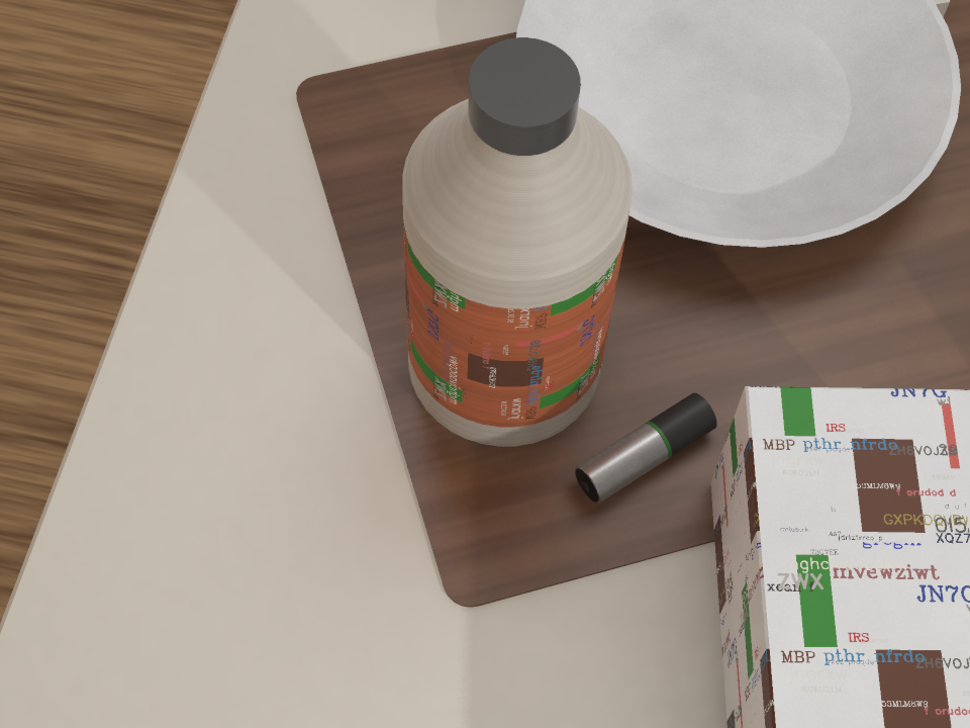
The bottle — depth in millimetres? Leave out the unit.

456

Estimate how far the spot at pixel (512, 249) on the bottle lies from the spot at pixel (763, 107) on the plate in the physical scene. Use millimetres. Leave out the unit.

204

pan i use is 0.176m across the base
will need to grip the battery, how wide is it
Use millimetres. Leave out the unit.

14

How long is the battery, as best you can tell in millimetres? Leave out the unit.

52

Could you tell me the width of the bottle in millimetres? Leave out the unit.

65

